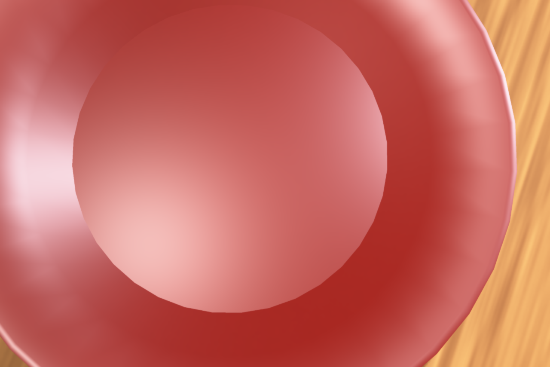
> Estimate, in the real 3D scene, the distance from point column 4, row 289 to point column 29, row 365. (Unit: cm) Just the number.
3
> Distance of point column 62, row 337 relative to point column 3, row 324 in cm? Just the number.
2.2
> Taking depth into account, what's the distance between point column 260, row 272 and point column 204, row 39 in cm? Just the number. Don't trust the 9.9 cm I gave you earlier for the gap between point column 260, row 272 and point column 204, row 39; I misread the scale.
9.8
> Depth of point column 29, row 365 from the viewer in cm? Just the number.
33.8
